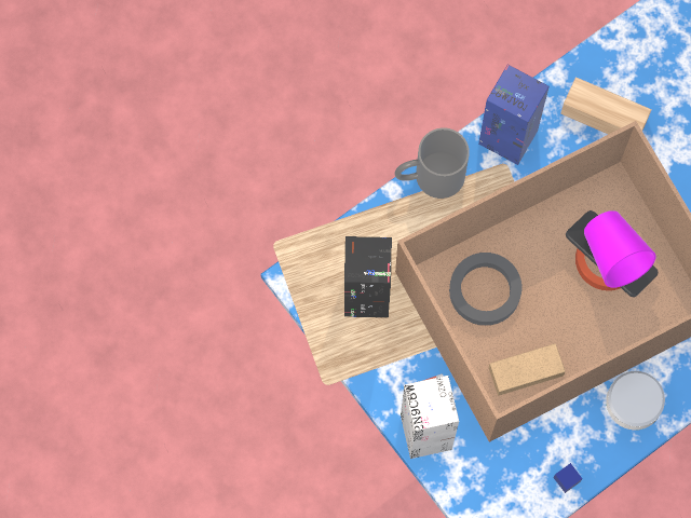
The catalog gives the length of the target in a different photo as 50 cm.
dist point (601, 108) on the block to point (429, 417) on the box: 61 cm.
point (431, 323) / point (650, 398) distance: 35 cm.
